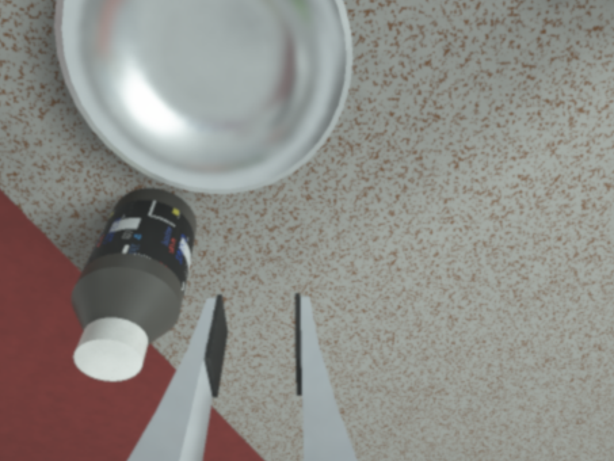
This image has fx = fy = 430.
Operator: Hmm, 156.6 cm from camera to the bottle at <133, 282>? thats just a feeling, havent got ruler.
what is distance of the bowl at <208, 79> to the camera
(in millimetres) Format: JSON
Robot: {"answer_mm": 236}
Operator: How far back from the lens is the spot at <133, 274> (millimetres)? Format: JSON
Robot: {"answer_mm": 212}
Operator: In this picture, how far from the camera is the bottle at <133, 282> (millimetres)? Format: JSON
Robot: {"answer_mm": 211}
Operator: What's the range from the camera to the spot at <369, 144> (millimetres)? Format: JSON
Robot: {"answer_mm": 273}
